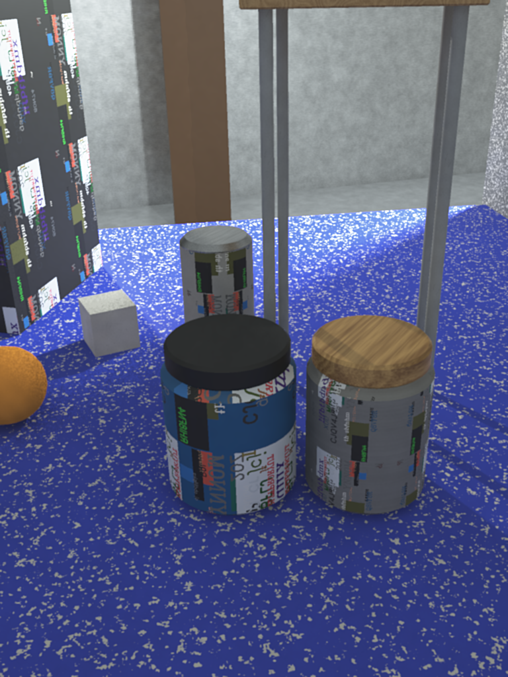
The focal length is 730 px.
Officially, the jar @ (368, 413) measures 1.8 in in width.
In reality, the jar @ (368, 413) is 1.8 in wide.
